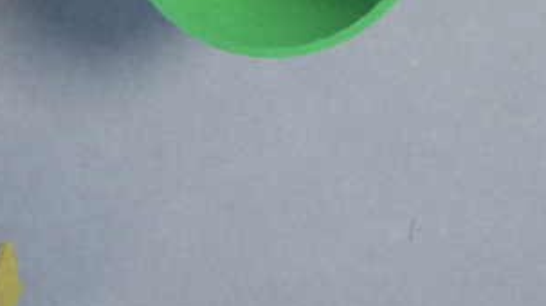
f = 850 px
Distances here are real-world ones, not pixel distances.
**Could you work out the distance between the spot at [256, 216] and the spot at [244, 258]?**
I get 22 millimeters.

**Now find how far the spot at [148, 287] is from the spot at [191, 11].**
Close to 174 millimeters.

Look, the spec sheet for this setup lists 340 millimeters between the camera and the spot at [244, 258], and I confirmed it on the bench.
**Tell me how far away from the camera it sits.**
It's 340 millimeters away.

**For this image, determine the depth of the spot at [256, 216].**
330 millimeters from the camera.

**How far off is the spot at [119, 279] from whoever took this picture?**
That's 344 millimeters.

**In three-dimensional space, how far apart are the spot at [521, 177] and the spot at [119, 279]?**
It comes to 161 millimeters.

